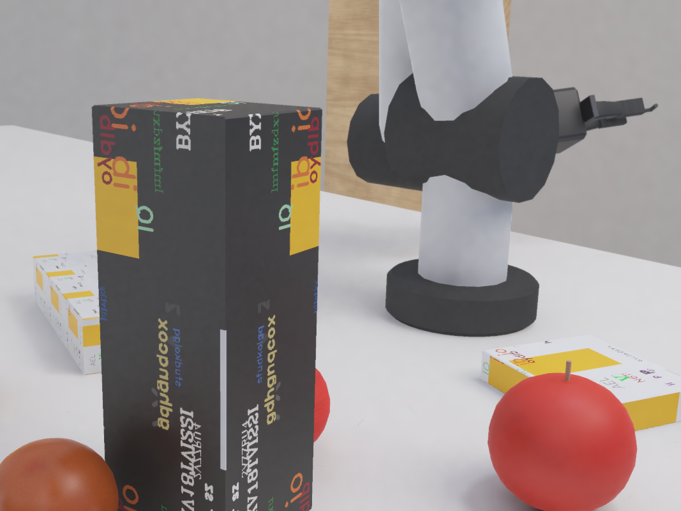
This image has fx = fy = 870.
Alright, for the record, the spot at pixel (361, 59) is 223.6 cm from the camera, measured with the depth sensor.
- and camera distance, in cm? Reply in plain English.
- Based on your figure, 223.6 cm.
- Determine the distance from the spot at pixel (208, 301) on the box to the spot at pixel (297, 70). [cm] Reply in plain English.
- It comes to 302.5 cm.
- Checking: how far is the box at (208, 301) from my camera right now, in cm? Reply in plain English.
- 35.2 cm.
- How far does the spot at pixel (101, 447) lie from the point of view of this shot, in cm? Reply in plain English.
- That's 49.1 cm.
